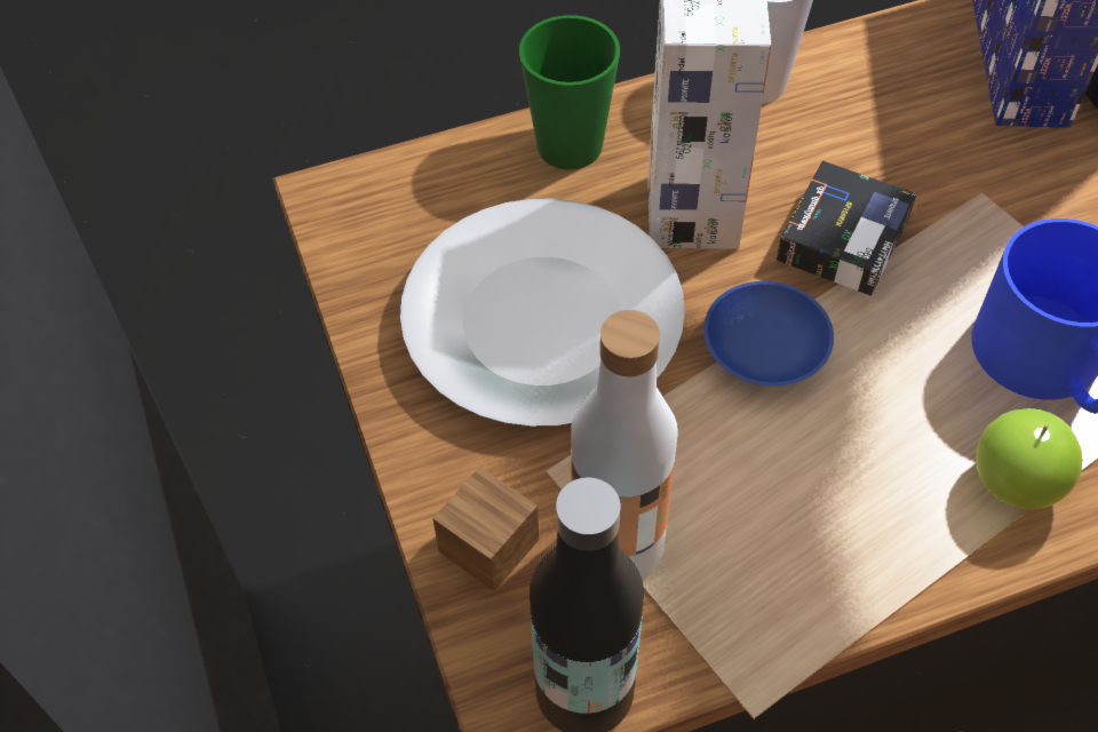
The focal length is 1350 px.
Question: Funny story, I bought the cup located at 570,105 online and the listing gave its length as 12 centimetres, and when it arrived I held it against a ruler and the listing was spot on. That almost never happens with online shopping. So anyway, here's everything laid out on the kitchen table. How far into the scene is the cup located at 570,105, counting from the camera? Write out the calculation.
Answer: Actual size ≈ 12.0 cm (given)
Endpoints: (569, 15), (569, 168)
Apparent size = 168 - 15 = 153 px
Depth = focal length × actual size / apparent size = 1350 × 12.0 / 153 = 105.9 cm
